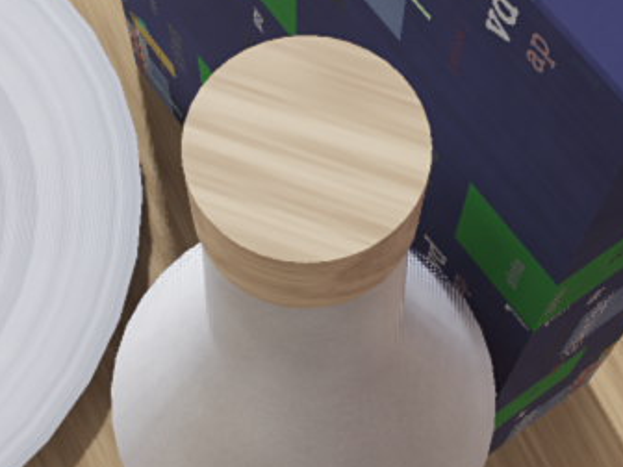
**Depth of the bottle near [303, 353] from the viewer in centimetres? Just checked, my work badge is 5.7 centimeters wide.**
The depth is 19.2 centimeters.

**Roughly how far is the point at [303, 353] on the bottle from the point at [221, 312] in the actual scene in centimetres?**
My estimate is 1.3 centimeters.

